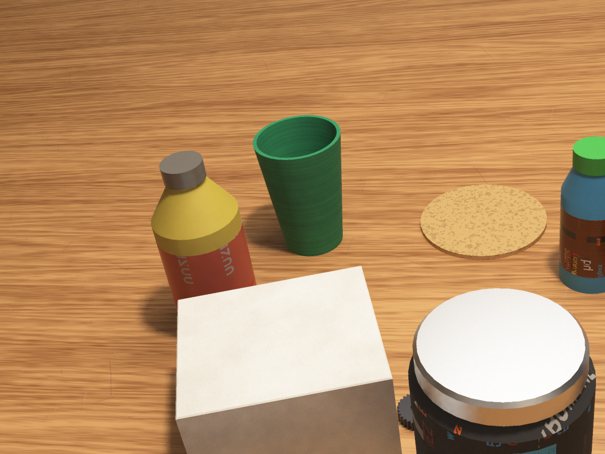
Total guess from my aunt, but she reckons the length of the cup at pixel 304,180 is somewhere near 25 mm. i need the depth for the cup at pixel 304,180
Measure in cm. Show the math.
Real size ≈ 11.3 cm
Endpoints: (296, 116), (299, 255)
Apparent size = √((299 − 296)² + (255 − 116)²) = 139 px
Focal length ≈ 860 px
Distance = focal length × real size / apparent size = 860 × 11.3 / 139 = 69.9 cm
